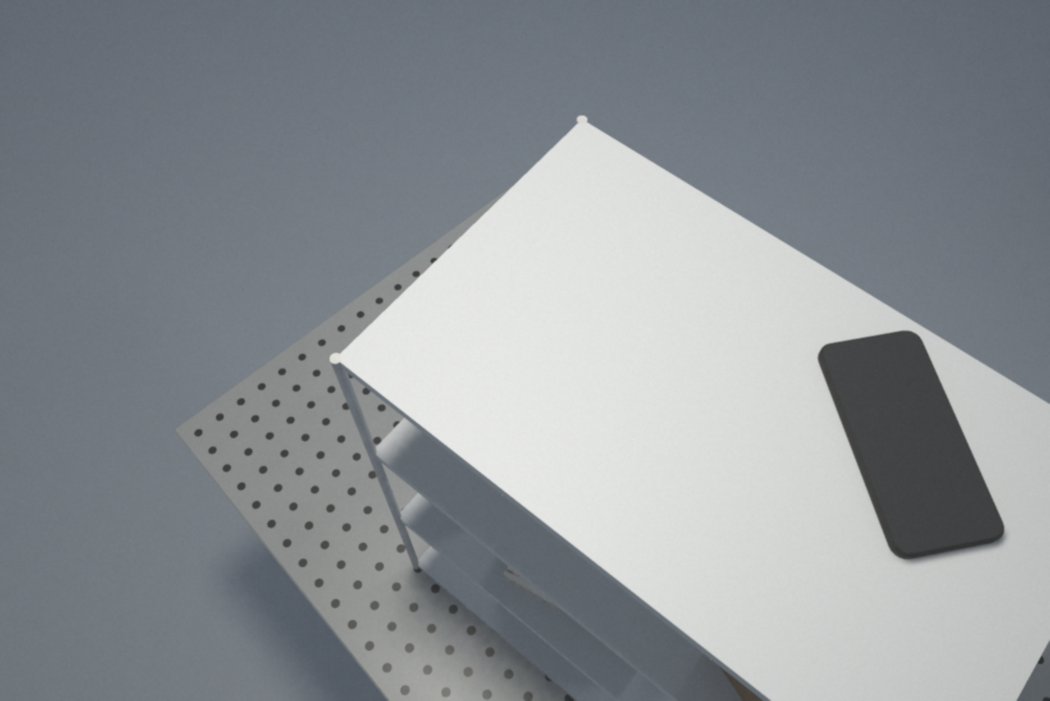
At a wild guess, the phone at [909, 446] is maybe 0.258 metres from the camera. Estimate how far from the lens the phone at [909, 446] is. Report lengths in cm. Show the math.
True size ≈ 14.9 cm
Opposite edges: (870, 336), (951, 550)
Size in the image = sqrt((951 - 870)^2 + (550 - 336)^2) = 229 px
Focal length ≈ 950 px
Distance from the camera = focal length * true size / size in the image = 950 * 14.9 / 229 = 61.8 cm
